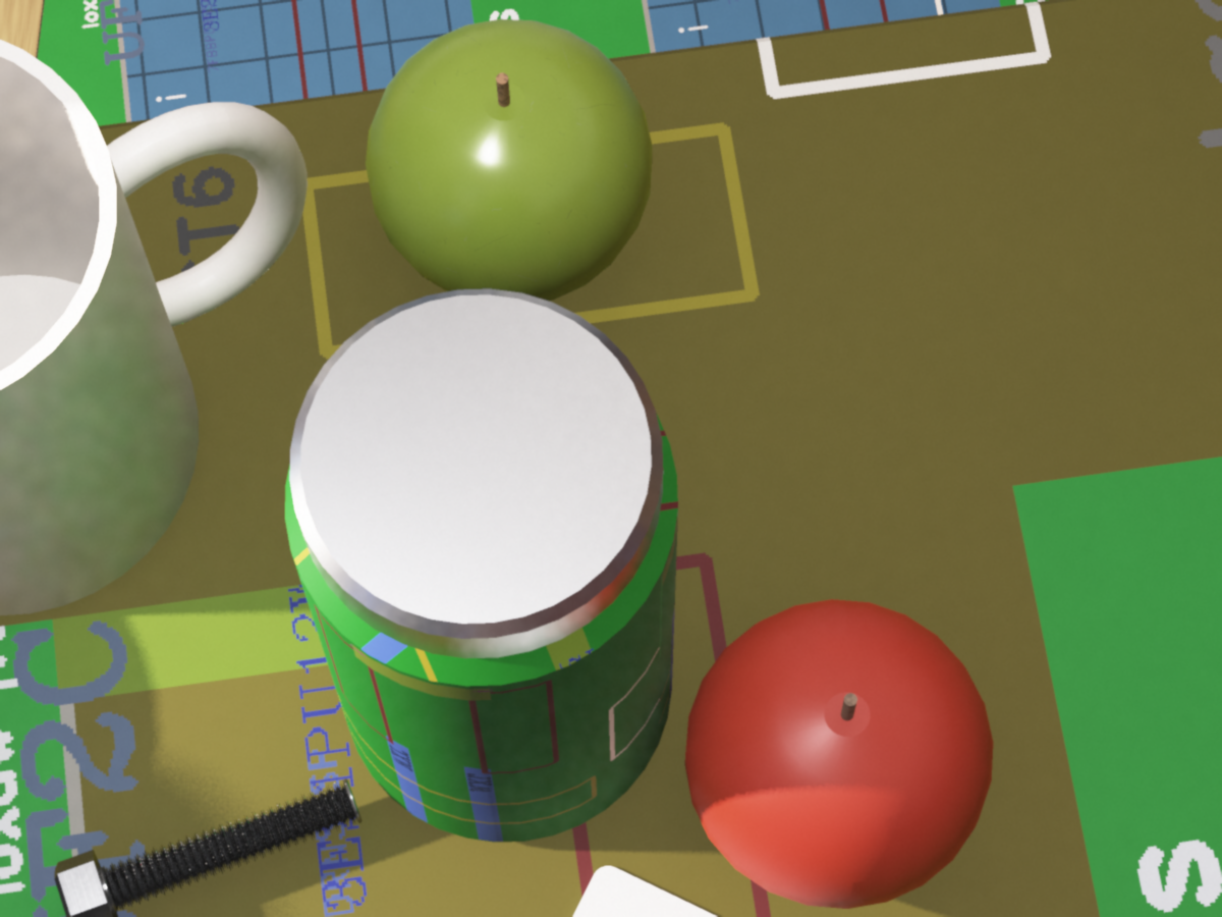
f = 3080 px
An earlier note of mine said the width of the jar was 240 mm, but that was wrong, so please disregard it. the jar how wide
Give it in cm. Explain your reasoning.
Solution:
Distance ~ 53.1 cm
Opposite edges: (296, 565), (675, 565)
Apparent span = 675 - 296 = 379 px
True span = distance * apparent span / focal length = 53.1 * 379 / 3080 = 6.5 cm
